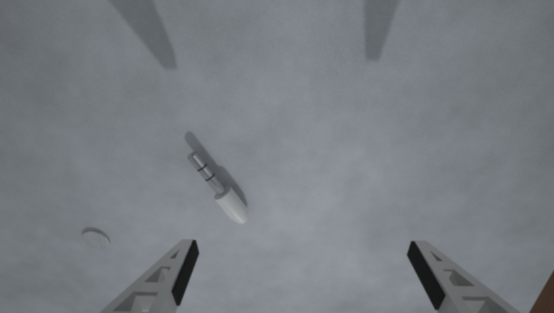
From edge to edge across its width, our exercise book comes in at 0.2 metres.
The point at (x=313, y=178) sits 0.15 metres from the camera.
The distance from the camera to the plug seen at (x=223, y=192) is 0.146 metres.
